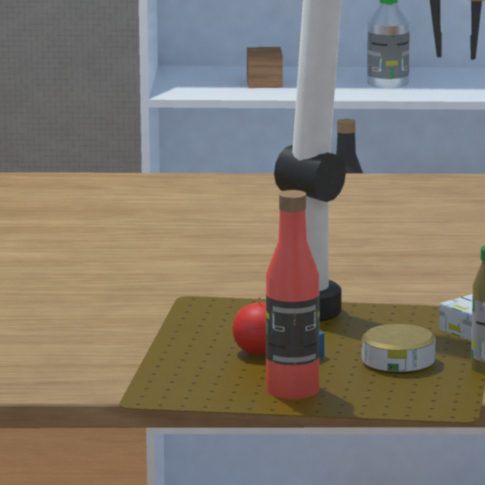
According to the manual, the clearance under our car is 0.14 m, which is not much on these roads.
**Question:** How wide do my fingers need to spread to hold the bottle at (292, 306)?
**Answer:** 0.06 m

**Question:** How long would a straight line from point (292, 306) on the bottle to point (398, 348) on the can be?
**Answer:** 0.16 m

